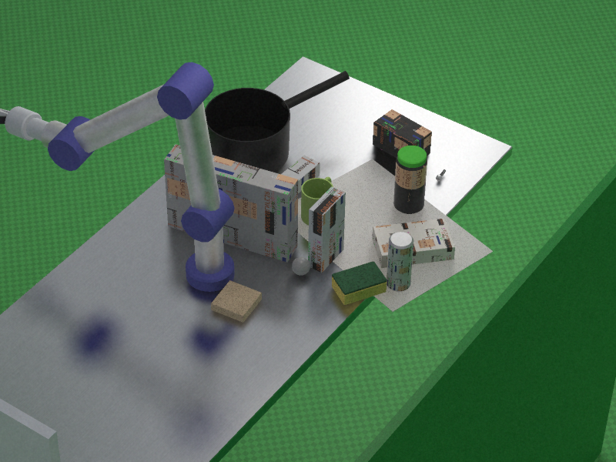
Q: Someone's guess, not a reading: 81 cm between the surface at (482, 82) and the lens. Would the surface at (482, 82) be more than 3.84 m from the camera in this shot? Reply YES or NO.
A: YES
